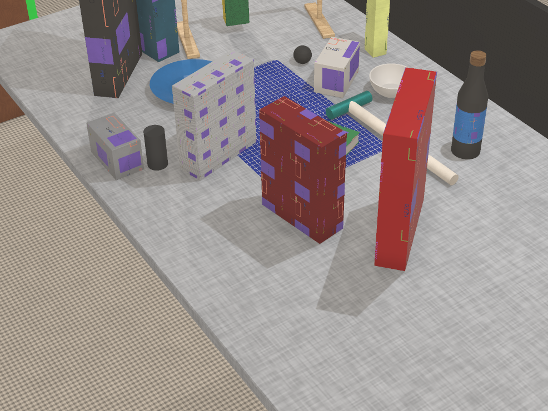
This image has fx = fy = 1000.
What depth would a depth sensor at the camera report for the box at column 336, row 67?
2.16m
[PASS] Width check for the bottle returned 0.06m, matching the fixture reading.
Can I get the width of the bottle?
0.06m
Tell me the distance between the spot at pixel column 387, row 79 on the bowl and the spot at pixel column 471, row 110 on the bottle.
0.35m
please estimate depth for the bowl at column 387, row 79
2.35m
